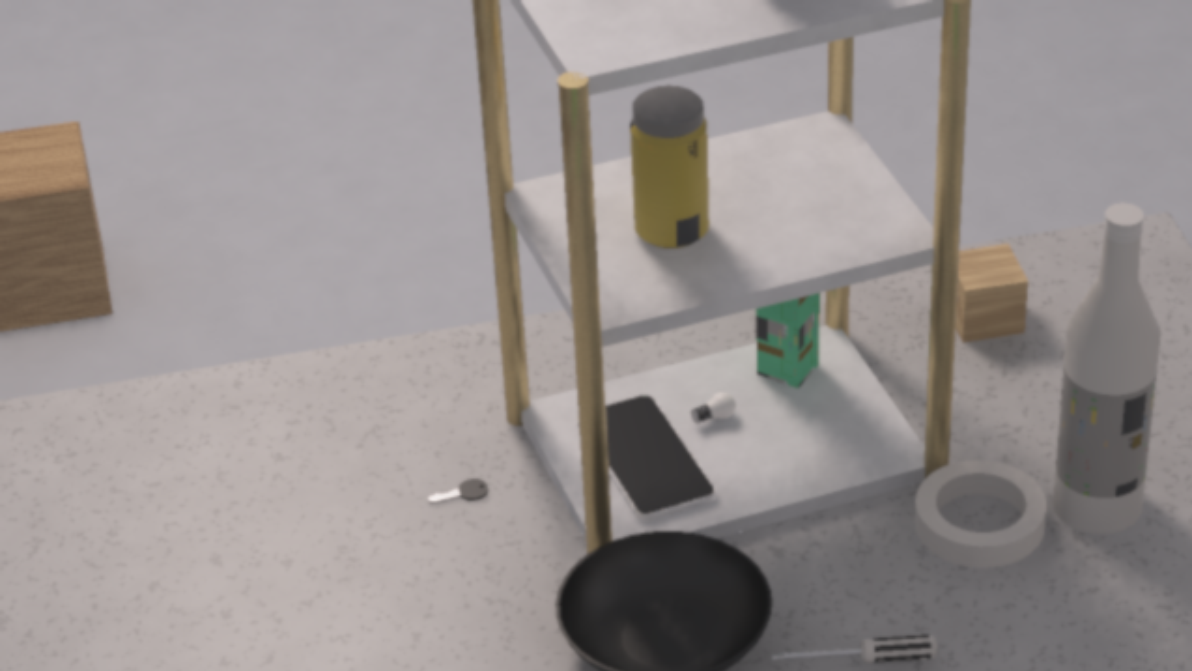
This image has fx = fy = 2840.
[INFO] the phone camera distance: 2.42 m
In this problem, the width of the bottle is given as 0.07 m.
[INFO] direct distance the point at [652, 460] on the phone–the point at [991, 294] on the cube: 0.34 m
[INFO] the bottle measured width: 0.07 m
